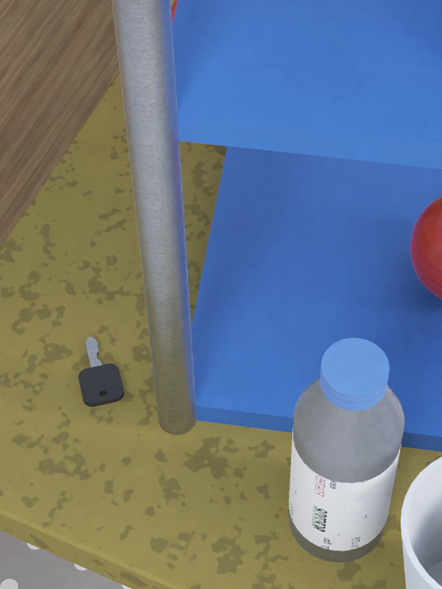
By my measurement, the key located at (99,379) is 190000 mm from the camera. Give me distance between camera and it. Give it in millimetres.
190000 mm can't be right. It looks like about 785 mm.
